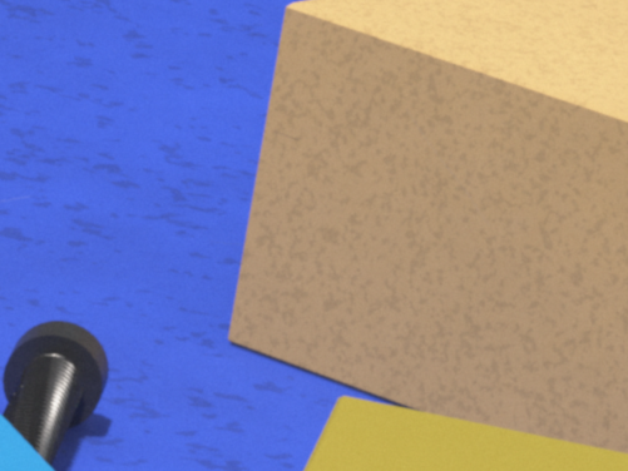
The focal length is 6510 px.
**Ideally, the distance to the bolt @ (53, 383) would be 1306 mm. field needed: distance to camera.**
The camera is 991 mm from the bolt @ (53, 383).

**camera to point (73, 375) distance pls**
Estimated at 1000 mm.

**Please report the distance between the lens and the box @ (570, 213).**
Roughly 1025 mm from the viewpoint.

